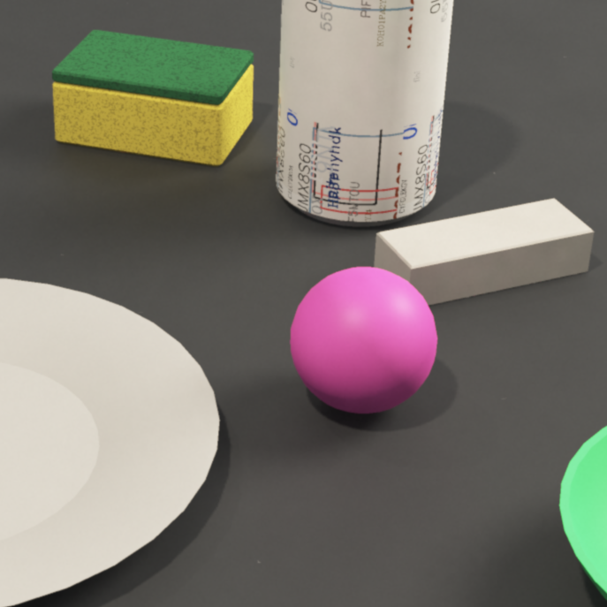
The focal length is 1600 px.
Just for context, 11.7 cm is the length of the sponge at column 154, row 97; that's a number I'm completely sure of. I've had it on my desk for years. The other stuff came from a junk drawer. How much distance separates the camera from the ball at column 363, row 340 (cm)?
67.6
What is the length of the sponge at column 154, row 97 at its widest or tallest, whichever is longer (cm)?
11.7
